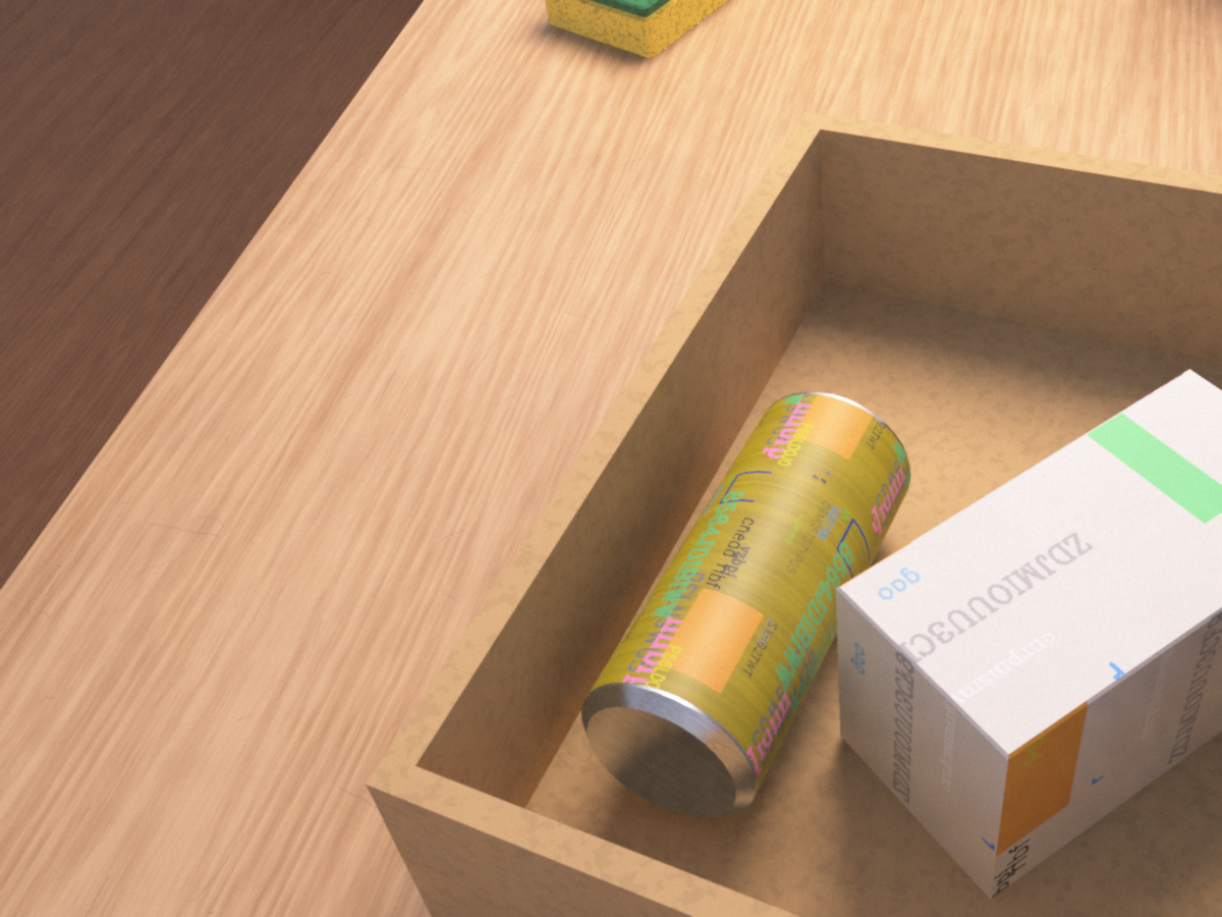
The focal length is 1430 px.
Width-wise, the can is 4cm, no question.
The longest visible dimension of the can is 11cm.
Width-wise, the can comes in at 4cm.
